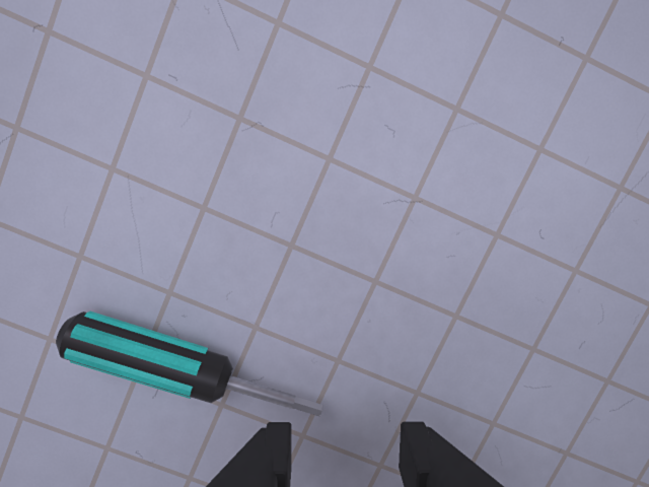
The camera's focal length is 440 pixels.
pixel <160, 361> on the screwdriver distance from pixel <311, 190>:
7.2 cm
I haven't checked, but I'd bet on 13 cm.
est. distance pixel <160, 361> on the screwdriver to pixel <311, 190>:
7.2 cm
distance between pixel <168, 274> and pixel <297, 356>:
5.3 cm
